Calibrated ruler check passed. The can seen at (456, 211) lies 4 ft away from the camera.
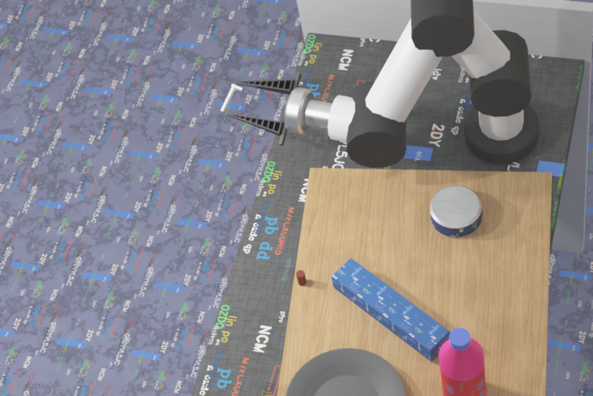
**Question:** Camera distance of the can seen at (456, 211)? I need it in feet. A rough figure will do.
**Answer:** 4 ft

